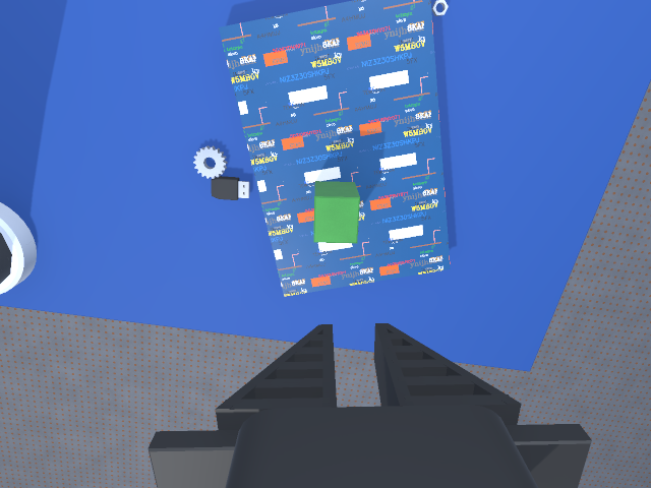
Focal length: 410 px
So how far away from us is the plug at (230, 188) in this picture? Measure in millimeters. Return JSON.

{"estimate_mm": 340}

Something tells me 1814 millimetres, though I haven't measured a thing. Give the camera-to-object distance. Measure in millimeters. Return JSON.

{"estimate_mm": 340}

